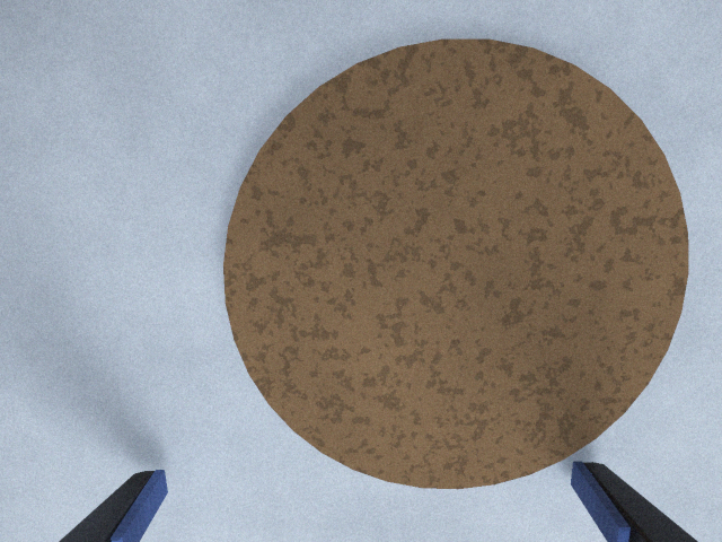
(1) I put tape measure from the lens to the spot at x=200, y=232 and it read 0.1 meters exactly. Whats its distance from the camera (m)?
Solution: 0.1 meters
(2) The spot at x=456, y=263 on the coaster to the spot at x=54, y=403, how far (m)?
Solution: About 0.1 meters
